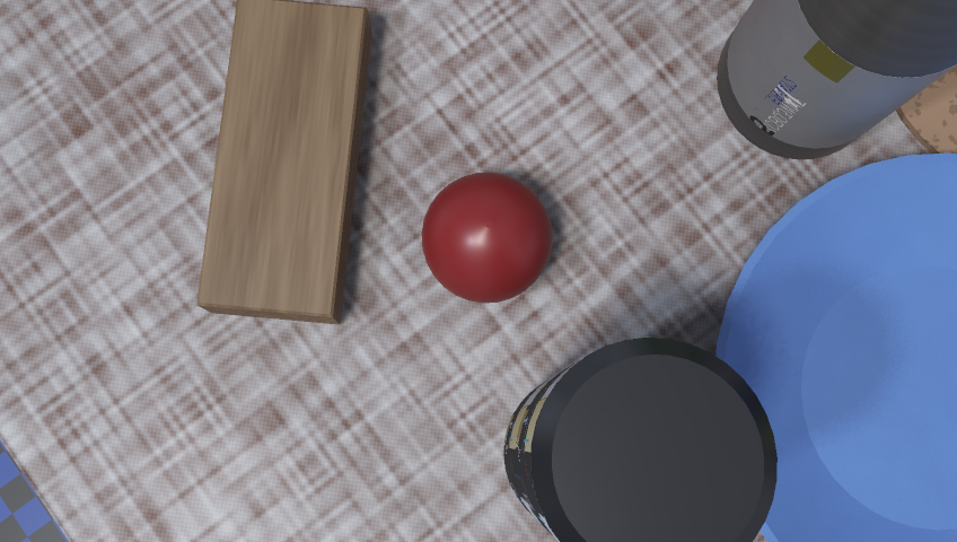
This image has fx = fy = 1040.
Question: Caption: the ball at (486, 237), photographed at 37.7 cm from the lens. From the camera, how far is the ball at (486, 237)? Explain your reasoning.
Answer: Distance ≈ 37.7 cm, as given
There's nothing to calculate: the depth is 37.7 cm.
